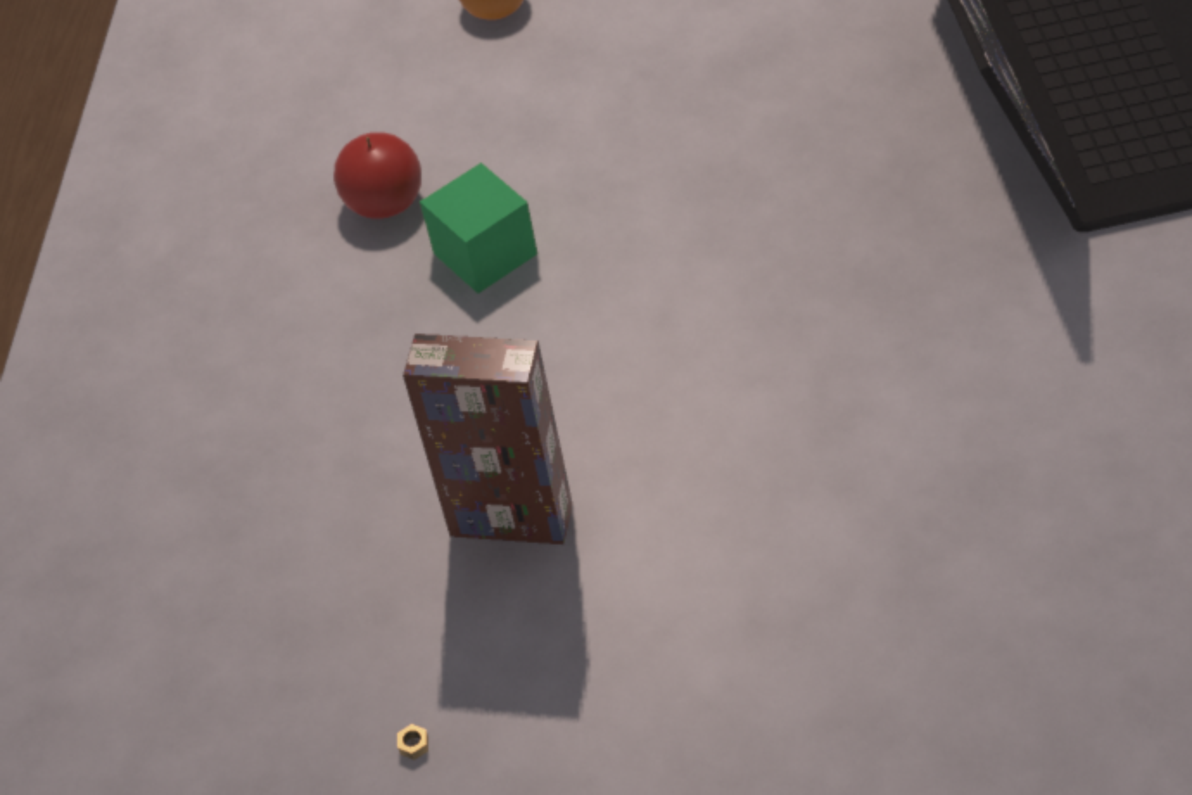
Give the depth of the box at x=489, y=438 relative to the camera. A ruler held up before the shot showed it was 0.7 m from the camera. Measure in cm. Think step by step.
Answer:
Distance = 70.0 cm (your figure)
So the depth is 70.0 cm.
